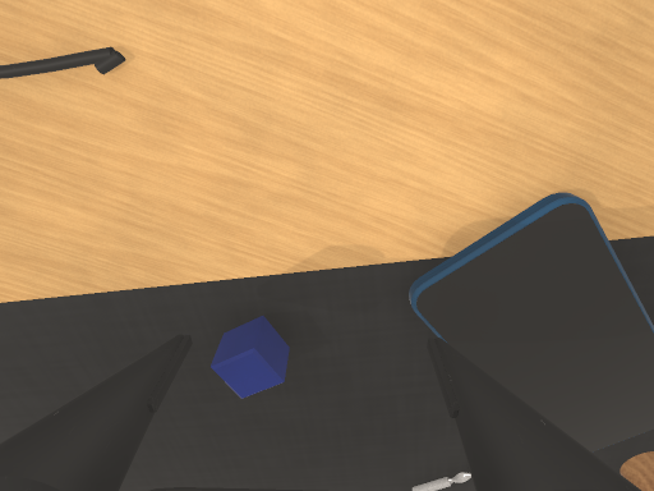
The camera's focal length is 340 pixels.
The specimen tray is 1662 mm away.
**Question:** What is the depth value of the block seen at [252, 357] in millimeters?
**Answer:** Approximately 141 mm

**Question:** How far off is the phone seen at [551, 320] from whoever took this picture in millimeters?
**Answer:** Approximately 149 mm

